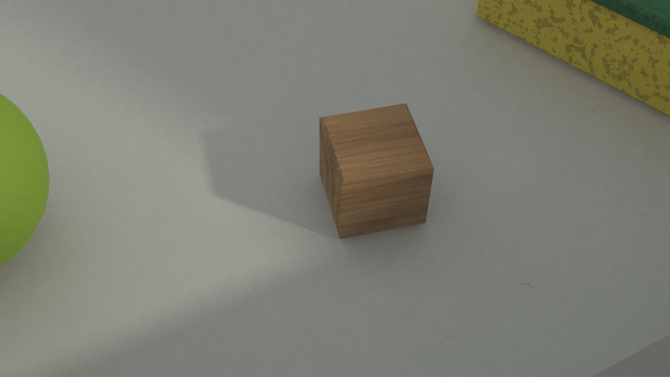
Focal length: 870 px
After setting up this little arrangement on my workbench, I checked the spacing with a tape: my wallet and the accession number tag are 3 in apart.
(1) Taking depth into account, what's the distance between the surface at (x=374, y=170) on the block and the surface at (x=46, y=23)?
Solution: 6.2 in
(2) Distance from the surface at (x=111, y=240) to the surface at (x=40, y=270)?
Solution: 0.9 in
